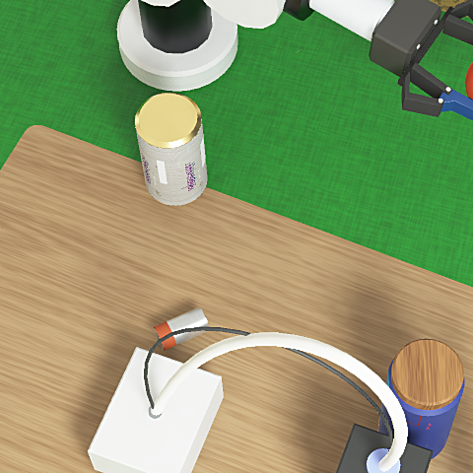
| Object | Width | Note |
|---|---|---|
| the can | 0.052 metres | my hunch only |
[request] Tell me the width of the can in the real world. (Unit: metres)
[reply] Approx. 0.064 metres
